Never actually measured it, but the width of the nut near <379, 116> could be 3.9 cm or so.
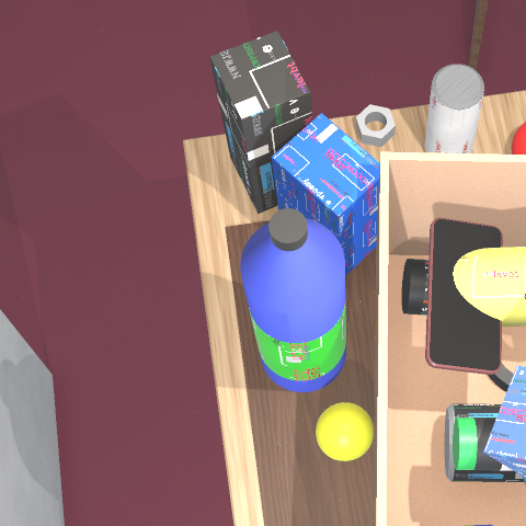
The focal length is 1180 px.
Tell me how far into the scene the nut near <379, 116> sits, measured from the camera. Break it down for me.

Actual size ≈ 4.2 cm
Edges: (356, 125), (395, 125)
Size in pixels = 395 - 356 = 39 px
Distance = focal length × actual size / size in pixels = 1180 × 4.2 / 39 = 127.1 cm
